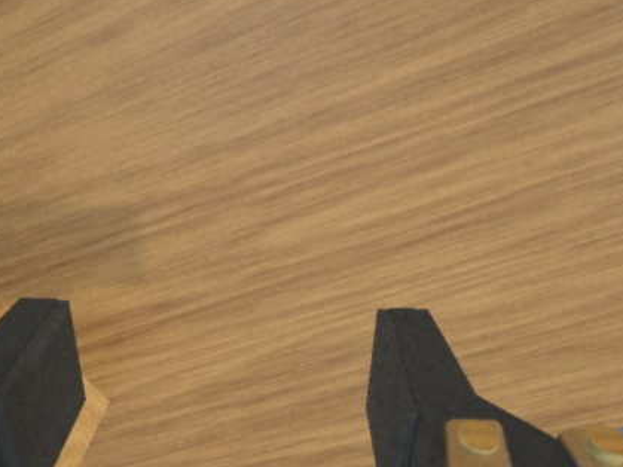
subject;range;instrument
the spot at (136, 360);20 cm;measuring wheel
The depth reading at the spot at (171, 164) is 16.7 cm.
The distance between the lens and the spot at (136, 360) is 20 cm.
